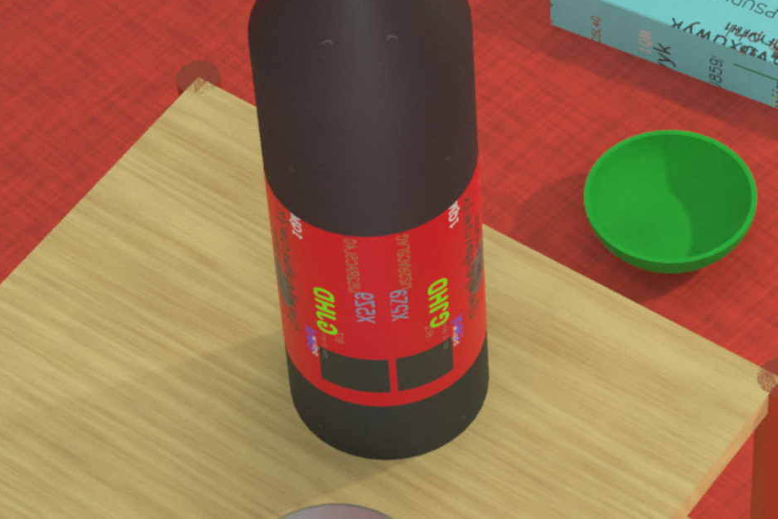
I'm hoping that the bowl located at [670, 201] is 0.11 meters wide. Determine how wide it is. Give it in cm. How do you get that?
Depth ≈ 198.0 cm
Opposite edges: (584, 201), (756, 201)
Size in pixels = 756 − 584 = 172 px
Focal length ≈ 3570 px
Actual size = depth × size in pixels ÷ focal length = 198.0 × 172 ÷ 3570 = 9.5 cm
